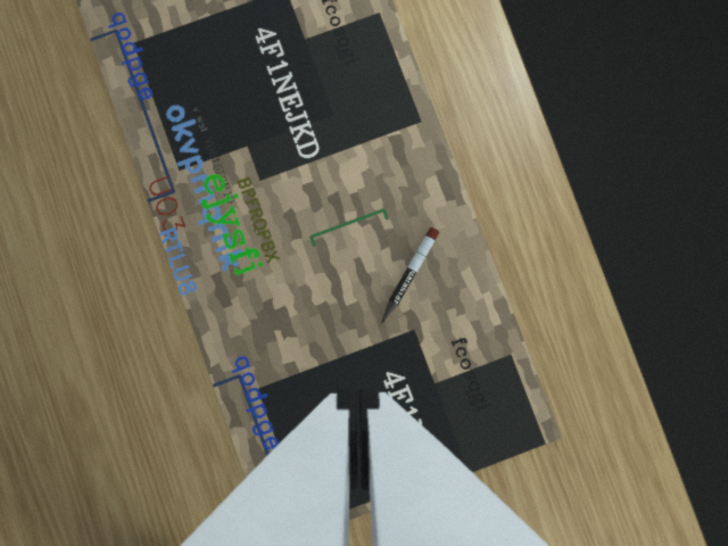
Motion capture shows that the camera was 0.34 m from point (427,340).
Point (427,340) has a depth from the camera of 0.34 m.
